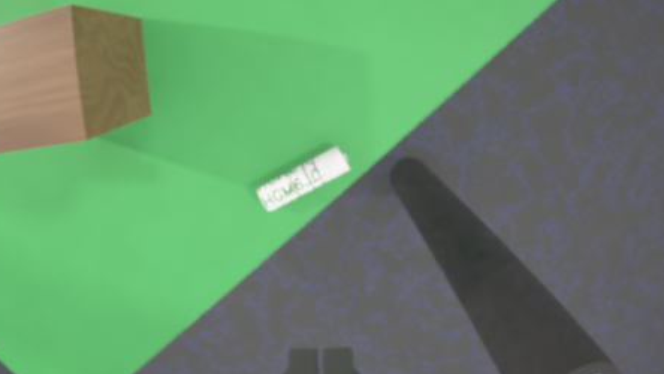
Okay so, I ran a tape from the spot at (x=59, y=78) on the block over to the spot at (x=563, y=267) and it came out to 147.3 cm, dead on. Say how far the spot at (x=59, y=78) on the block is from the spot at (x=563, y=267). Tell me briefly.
The stated value is 147.3 cm.
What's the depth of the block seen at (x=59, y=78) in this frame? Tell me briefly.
Depth: 18.2 cm.
